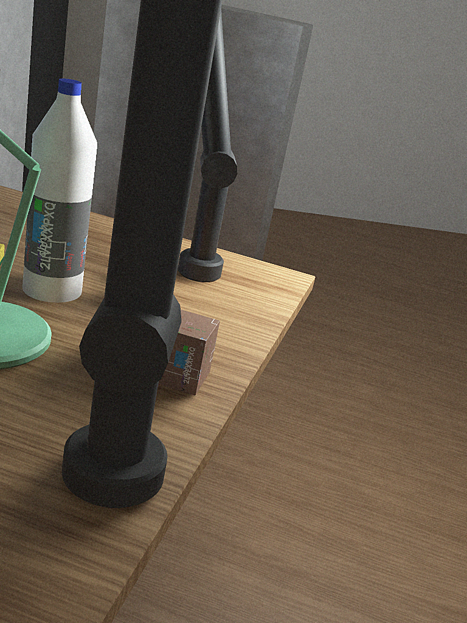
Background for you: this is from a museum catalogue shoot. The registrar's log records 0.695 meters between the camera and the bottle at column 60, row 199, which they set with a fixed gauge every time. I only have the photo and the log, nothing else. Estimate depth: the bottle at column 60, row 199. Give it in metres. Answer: 0.695
